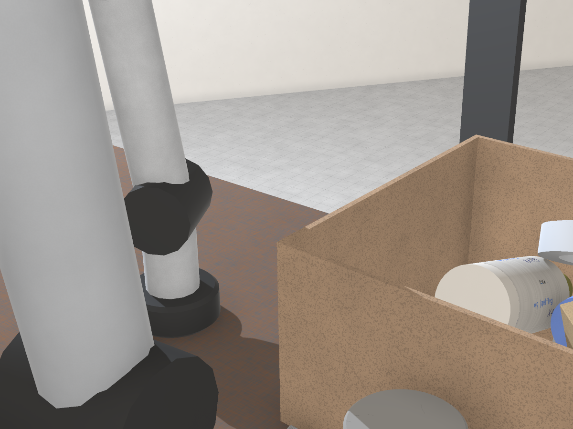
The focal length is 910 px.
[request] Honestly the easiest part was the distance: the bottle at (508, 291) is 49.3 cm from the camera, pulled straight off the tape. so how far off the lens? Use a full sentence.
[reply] The range from the camera to the bottle at (508, 291) is 49.3 cm.
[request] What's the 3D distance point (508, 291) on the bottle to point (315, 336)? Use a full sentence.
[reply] The Euclidean distance from point (508, 291) on the bottle to point (315, 336) measures 11.3 cm.
